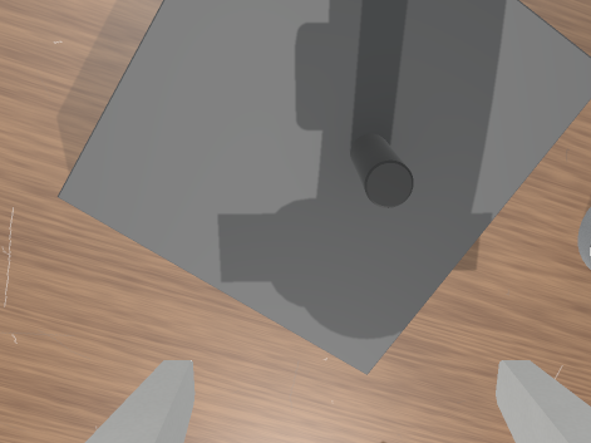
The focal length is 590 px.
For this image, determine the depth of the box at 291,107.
About 28 cm

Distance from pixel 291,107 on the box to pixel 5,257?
About 18 cm

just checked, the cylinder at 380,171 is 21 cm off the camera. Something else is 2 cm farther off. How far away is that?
23 cm

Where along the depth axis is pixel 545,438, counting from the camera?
About 10 cm

